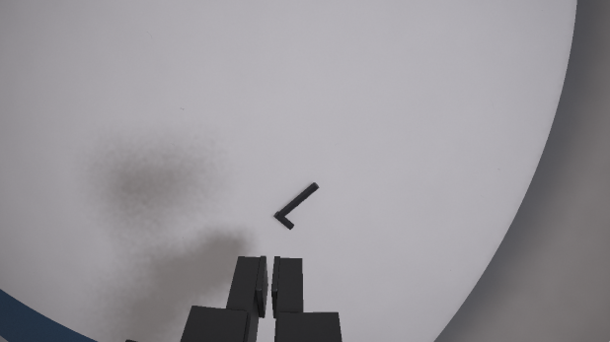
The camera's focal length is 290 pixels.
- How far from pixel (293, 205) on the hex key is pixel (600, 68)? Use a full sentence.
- From pixel (293, 205) on the hex key to pixel (600, 68) it is 25.4 cm.
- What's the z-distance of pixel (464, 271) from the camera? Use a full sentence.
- Pixel (464, 271) has a depth from the camera of 19.9 cm.
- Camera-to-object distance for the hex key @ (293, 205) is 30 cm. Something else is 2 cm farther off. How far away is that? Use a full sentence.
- It works out to 32 cm.
